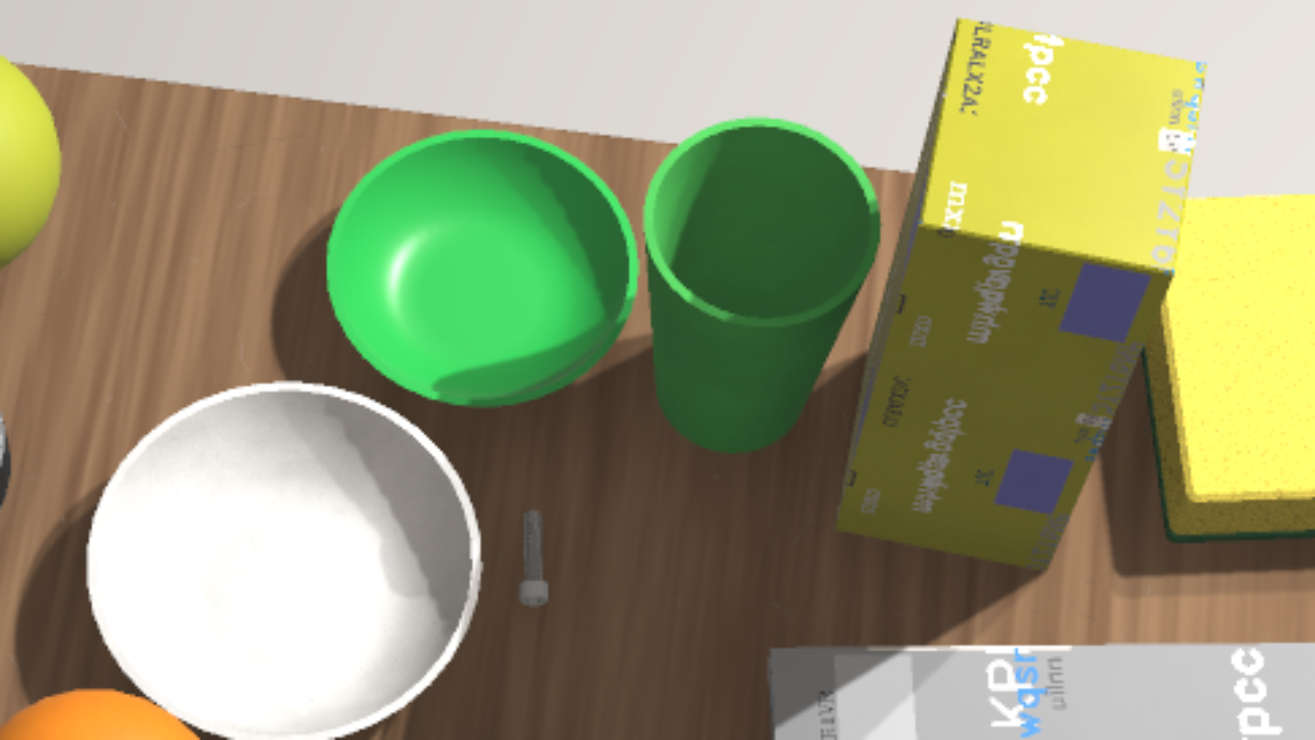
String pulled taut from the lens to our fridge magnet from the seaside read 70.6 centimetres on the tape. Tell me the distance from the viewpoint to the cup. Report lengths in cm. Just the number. 113.9
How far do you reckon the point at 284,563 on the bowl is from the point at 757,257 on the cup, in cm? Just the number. 18.5
